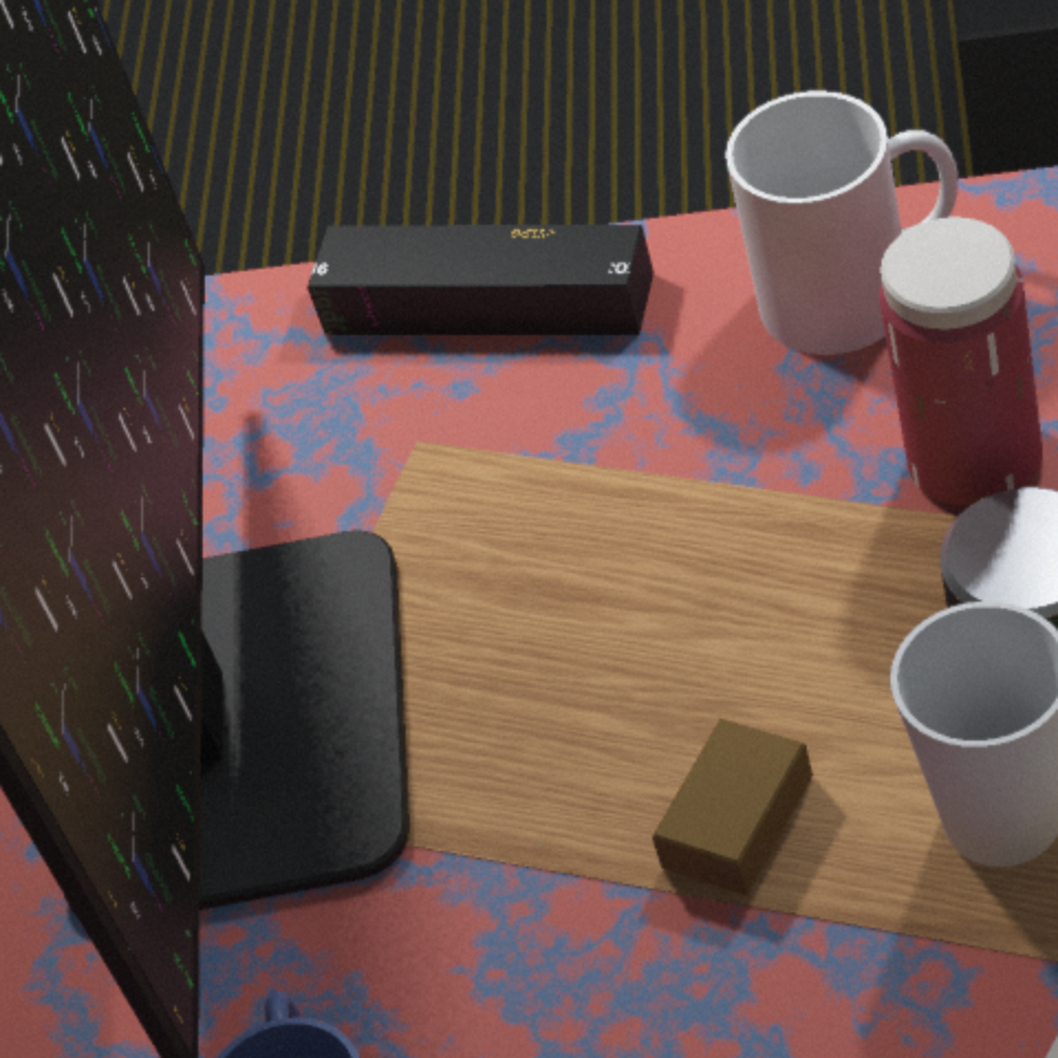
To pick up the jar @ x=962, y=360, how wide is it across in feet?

0.2

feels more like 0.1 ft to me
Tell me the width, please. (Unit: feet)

0.2

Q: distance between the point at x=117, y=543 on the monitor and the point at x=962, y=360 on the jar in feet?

1.3

